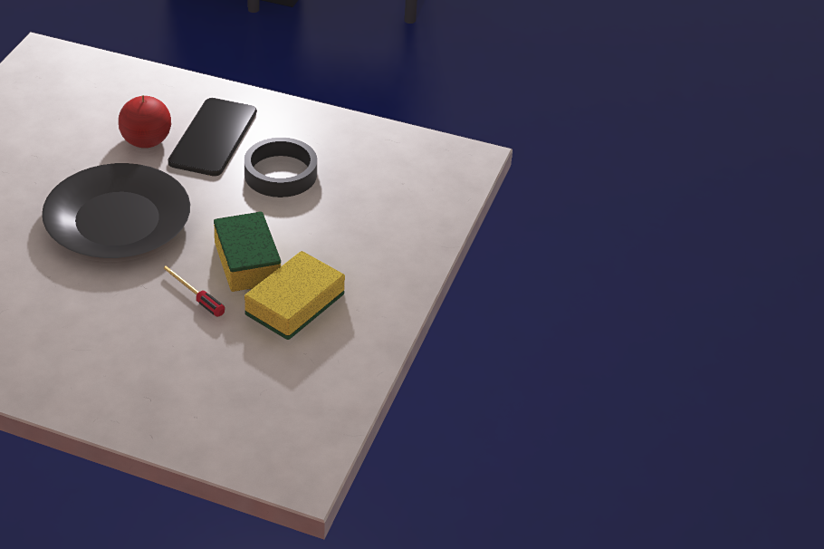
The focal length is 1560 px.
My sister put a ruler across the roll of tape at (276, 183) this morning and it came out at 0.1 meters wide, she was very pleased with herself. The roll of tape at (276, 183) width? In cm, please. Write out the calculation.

Real size = 10.0 cm (from the question)
There's nothing to calculate: the width is 10.0 cm.
